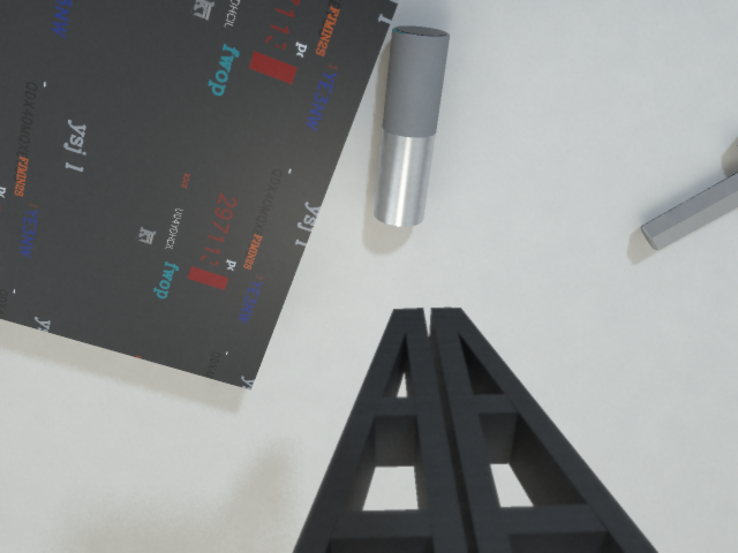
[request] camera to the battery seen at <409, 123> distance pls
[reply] Roughly 16.5 cm
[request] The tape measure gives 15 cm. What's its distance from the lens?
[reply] 15 cm
